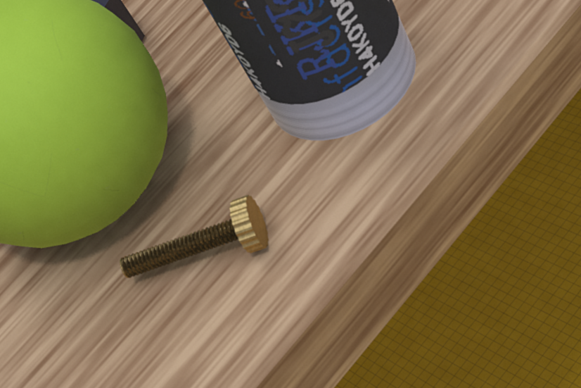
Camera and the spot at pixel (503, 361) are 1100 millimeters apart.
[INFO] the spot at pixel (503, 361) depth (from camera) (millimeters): 1100
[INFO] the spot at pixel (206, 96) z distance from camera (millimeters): 335
